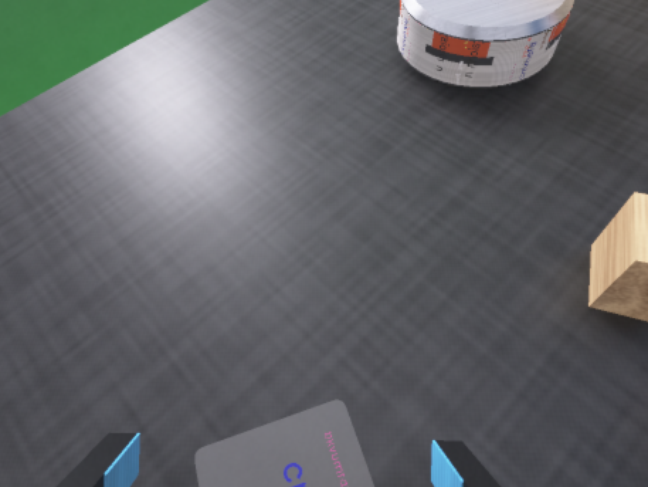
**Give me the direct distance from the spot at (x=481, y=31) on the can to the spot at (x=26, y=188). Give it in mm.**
236 mm.

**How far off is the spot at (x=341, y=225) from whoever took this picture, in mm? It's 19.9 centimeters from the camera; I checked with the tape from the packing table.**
199 mm.

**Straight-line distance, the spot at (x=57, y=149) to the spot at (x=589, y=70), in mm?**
286 mm.

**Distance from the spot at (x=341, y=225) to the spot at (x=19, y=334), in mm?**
141 mm.

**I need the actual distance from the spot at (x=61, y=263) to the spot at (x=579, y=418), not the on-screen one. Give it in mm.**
212 mm.

